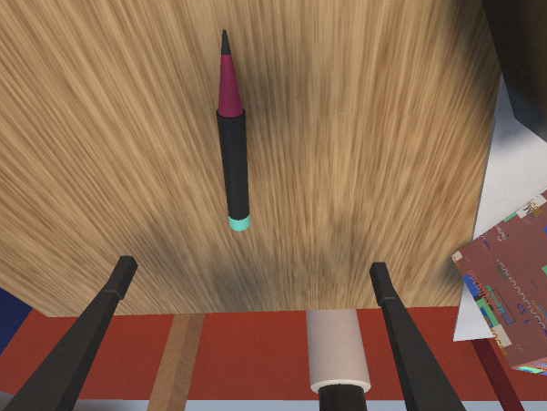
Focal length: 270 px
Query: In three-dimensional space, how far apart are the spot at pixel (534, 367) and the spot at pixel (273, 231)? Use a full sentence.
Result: In the real scene, the spot at pixel (534, 367) and the spot at pixel (273, 231) are separated by 6.4 inches, point to point.
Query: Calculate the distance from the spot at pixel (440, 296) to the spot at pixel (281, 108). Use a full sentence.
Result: Between the spot at pixel (440, 296) and the spot at pixel (281, 108), the distance is 9 inches.
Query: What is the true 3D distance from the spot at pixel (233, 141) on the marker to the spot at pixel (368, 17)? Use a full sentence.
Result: The distance from the spot at pixel (233, 141) on the marker to the spot at pixel (368, 17) is 2.8 inches.
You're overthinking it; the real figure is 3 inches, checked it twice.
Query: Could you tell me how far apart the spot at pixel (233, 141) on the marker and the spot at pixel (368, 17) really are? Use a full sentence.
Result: The 3D distance between the spot at pixel (233, 141) on the marker and the spot at pixel (368, 17) comes to 3 inches.
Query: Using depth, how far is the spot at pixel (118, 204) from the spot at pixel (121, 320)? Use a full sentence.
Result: A straight line from the spot at pixel (118, 204) to the spot at pixel (121, 320) would be 94 inches long.
